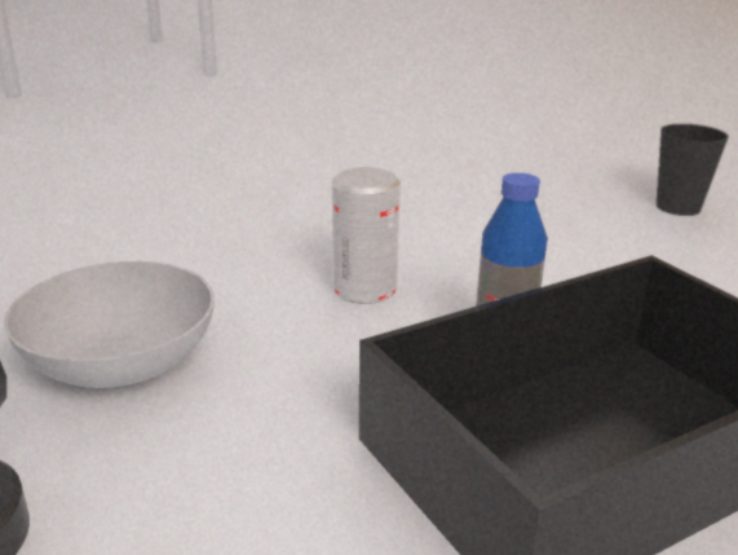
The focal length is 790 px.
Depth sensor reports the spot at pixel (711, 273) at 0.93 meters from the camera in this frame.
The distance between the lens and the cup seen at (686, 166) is 1.04 meters.
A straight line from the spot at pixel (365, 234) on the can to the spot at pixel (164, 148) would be 0.62 meters long.
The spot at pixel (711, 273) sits 0.93 meters from the camera.
